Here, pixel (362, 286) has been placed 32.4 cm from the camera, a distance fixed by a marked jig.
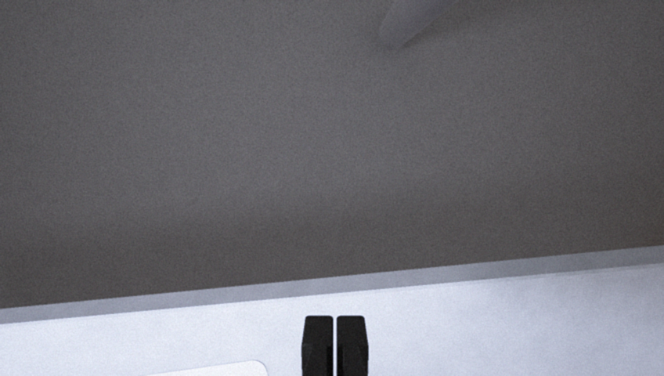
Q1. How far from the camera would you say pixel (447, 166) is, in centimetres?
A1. 138.6

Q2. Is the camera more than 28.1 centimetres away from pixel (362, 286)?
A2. Yep.

